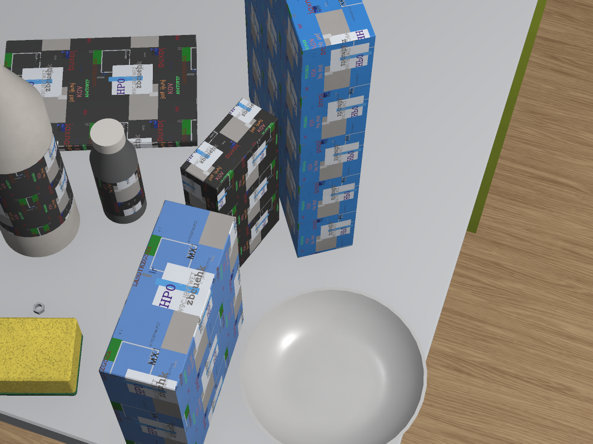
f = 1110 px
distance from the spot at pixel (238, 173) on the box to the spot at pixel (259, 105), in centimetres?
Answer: 18.2 centimetres.
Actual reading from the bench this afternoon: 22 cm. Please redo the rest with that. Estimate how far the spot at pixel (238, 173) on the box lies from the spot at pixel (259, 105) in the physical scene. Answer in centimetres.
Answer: 22 centimetres.
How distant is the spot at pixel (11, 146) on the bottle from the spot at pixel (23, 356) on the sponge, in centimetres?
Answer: 23.3 centimetres.
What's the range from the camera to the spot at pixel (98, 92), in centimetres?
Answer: 140.9 centimetres.
